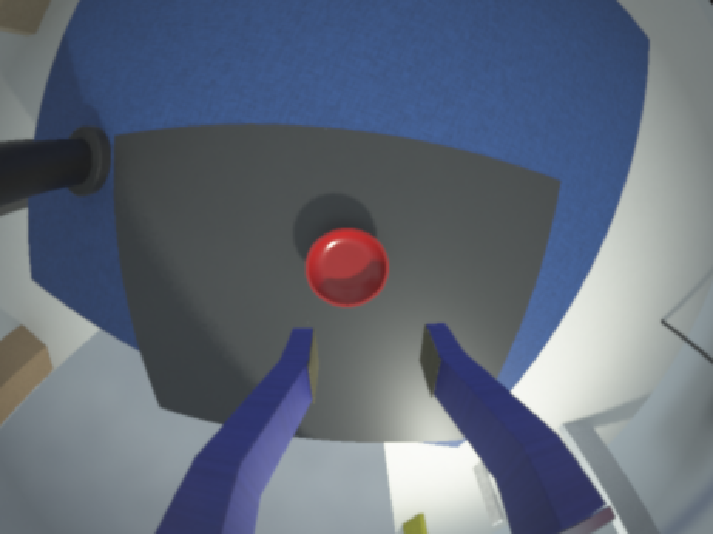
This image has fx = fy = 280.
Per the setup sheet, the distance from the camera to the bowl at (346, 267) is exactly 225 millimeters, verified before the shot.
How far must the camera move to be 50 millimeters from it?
Going by the figure you gave, it's 175 millimeters.
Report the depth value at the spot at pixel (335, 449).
Depth: 478 millimeters.
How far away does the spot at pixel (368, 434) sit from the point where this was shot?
The camera is 302 millimeters from the spot at pixel (368, 434).
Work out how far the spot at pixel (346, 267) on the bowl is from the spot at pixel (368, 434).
It comes to 216 millimeters.
